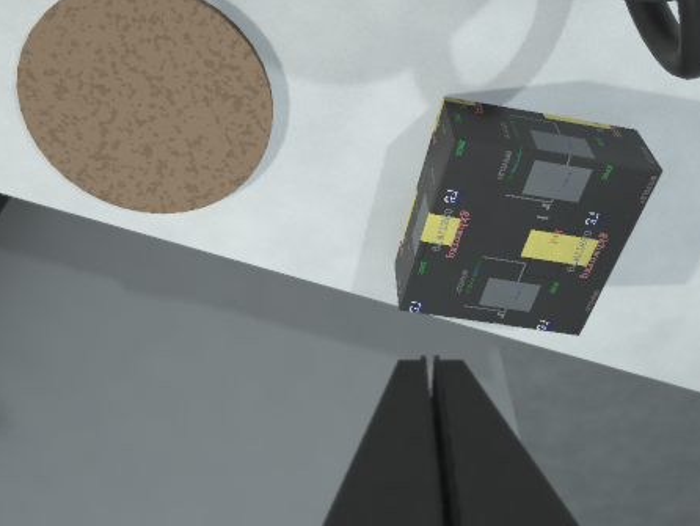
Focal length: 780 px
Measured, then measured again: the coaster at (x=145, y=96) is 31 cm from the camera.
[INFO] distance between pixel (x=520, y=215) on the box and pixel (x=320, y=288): 69 cm
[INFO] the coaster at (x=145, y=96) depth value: 31 cm
